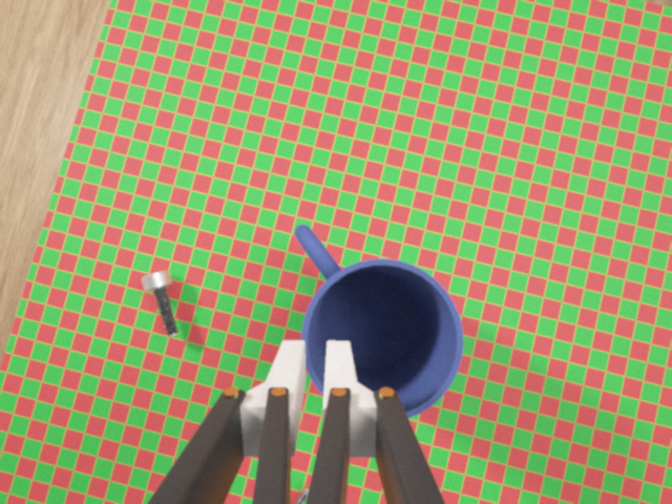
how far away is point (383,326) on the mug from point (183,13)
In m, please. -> 0.281 m
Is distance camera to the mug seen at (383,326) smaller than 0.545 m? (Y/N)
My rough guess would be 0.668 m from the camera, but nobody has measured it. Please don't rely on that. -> Y
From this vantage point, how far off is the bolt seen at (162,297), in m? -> 0.29 m
